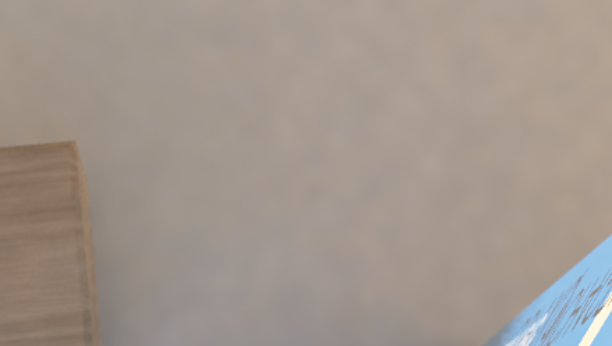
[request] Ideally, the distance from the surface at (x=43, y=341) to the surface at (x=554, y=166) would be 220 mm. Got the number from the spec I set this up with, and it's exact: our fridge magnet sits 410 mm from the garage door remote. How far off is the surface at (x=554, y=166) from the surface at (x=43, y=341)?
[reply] about 112 mm
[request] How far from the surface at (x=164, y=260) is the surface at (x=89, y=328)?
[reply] about 44 mm
